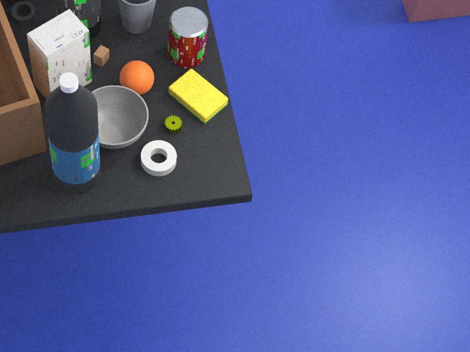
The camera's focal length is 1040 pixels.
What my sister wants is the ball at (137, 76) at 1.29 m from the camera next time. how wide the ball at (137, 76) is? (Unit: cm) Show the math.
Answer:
Distance ≈ 196.6 cm
Endpoints: (122, 69), (153, 84)
Apparent size = sqrt((153 - 122)^2 + (84 - 69)^2) = 34 px
Real size = distance * apparent size / focal length = 196.6 * 34 / 1040 = 6.4 cm
